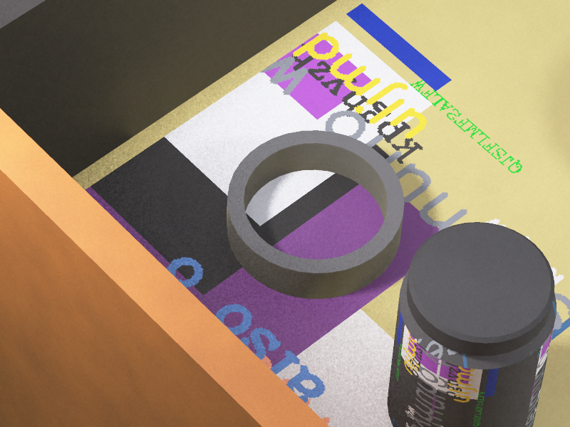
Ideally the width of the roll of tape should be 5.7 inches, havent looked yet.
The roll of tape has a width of 3.6 inches.
